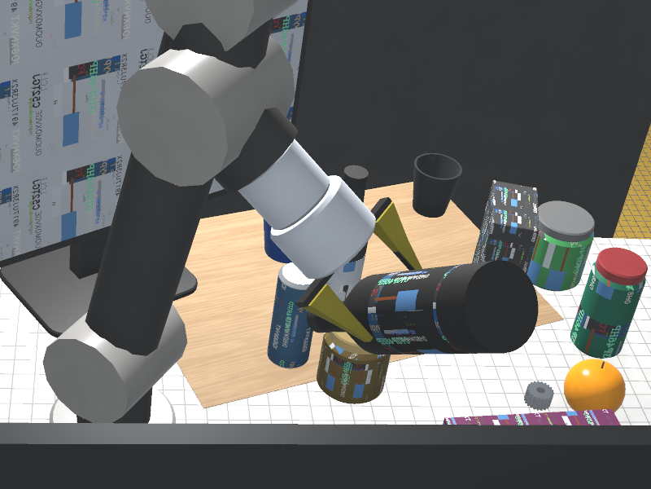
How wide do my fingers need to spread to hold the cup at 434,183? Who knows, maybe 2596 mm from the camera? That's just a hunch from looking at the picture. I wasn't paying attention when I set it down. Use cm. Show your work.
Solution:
Distance from the camera ≈ 187.1 cm
Edges: (413, 184), (455, 186)
Size in pixels = √((455 − 413)² + (186 − 184)²) = 42 px
Focal length ≈ 1260 px
Actual size = distance from the camera × size in pixels / focal length = 187.1 × 42 / 1260 = 6.2 cm
